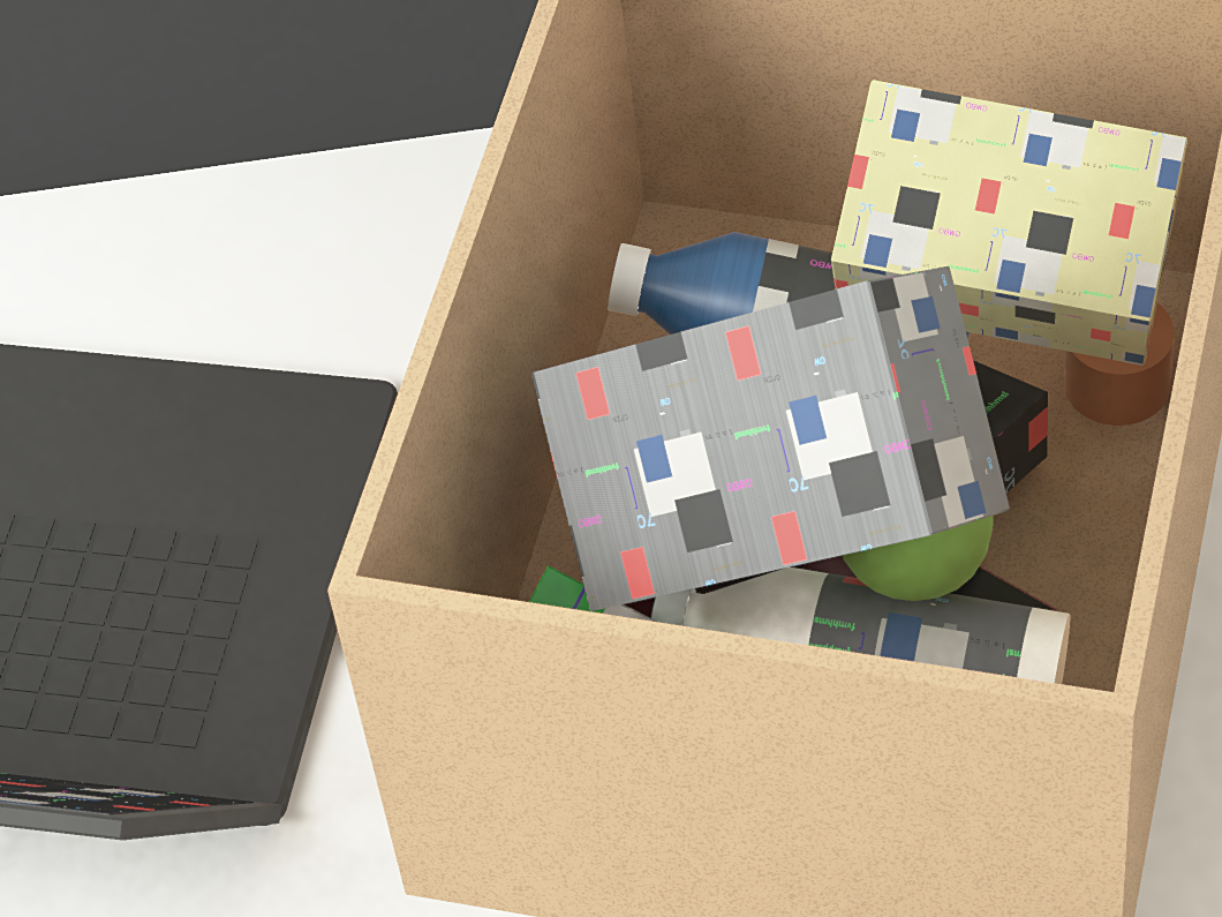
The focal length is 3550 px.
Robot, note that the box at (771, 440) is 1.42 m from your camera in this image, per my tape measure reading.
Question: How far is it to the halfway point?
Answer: 0.71 m

